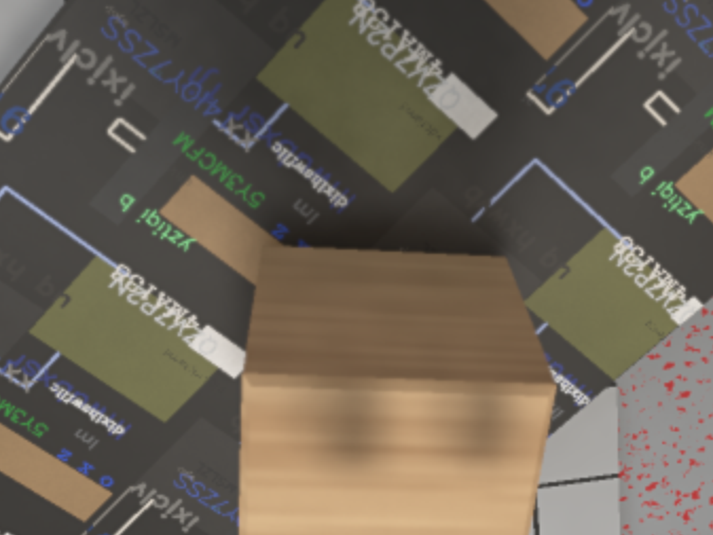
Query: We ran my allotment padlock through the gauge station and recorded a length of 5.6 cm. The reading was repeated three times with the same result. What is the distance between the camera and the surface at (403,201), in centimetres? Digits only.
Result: 18.3
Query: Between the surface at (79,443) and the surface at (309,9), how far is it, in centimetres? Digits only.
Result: 11.1
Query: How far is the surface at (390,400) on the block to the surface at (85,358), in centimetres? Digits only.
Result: 8.2
